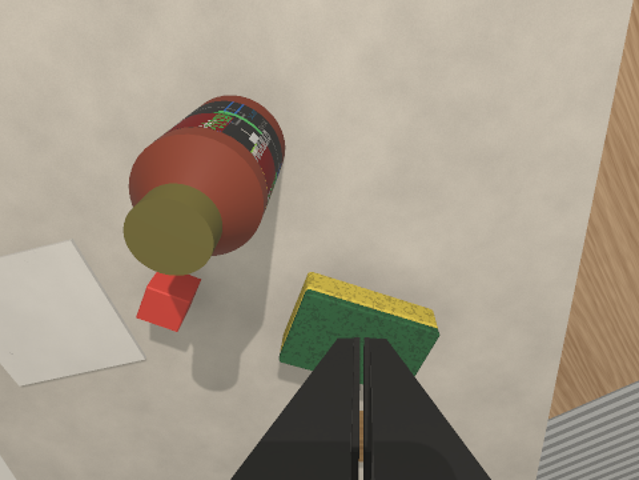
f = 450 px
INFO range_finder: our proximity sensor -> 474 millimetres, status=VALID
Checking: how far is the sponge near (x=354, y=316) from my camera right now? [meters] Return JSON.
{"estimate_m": 0.275}
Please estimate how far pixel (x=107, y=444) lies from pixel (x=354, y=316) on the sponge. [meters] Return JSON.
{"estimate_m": 0.248}
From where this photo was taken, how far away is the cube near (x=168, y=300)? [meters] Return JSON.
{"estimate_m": 0.277}
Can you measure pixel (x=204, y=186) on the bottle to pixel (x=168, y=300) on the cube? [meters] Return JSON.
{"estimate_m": 0.131}
